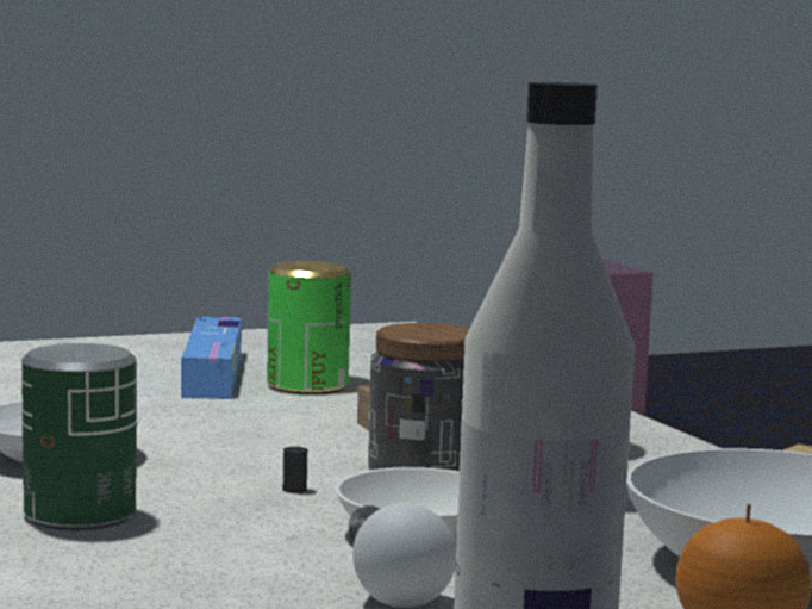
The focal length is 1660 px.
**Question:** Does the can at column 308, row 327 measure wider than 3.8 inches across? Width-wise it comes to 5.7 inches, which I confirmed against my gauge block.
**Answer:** Yes

